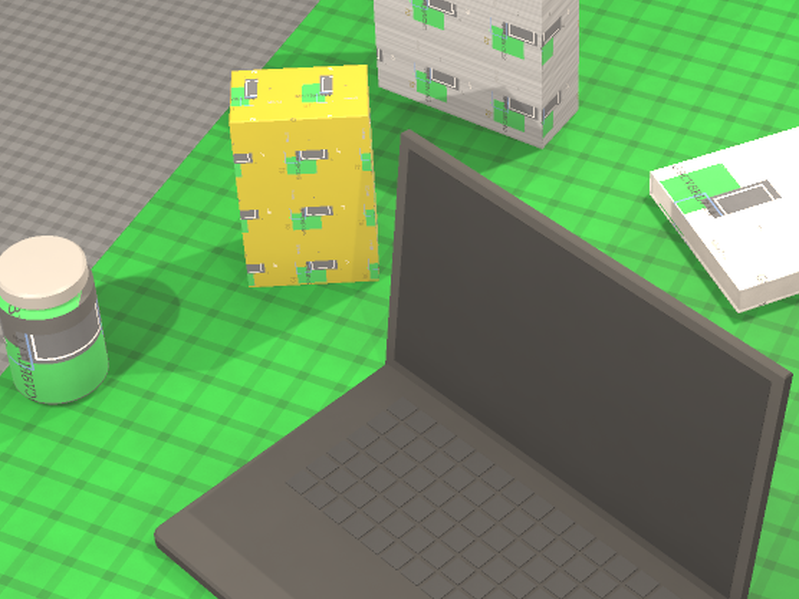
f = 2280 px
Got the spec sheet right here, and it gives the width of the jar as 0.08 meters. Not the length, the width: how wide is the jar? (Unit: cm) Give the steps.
Actual span ≈ 8.0 cm (from the question)
Answer: 8.0 cm
